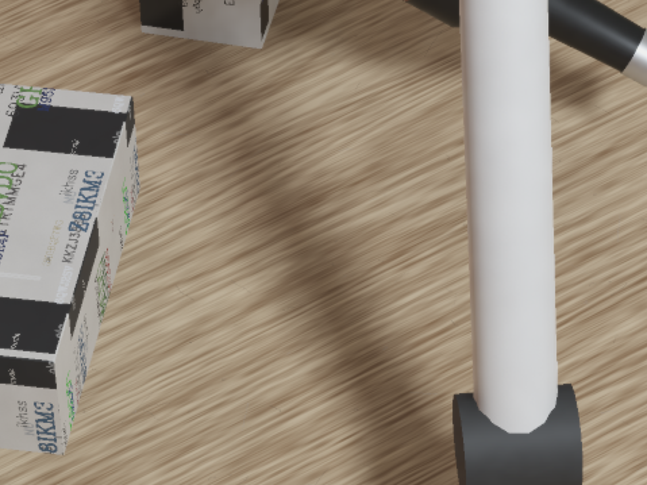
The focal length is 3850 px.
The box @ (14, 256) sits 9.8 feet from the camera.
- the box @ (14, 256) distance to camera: 9.8 feet.
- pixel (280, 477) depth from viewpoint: 9.7 feet.
